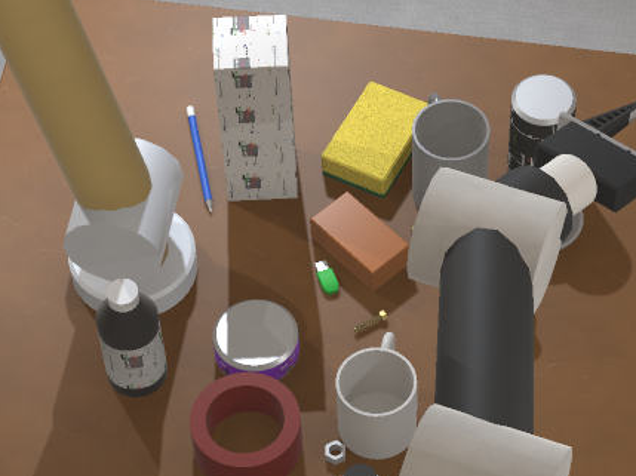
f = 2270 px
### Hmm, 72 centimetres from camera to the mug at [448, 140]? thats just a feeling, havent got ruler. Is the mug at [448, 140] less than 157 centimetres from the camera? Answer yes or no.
no

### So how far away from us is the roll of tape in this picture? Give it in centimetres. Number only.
222

